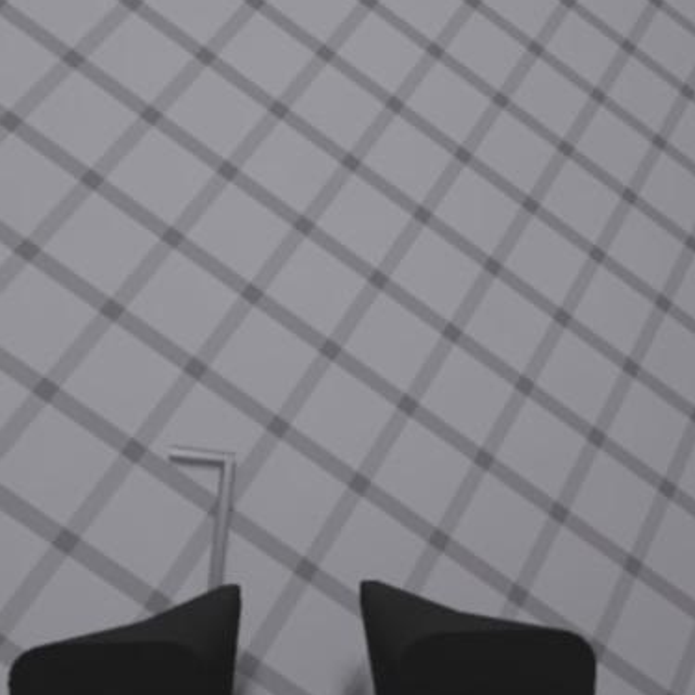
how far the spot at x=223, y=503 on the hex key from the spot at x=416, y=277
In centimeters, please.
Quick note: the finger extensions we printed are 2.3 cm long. 8.7
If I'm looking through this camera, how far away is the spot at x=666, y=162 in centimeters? 23.9
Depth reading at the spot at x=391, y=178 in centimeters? 20.5
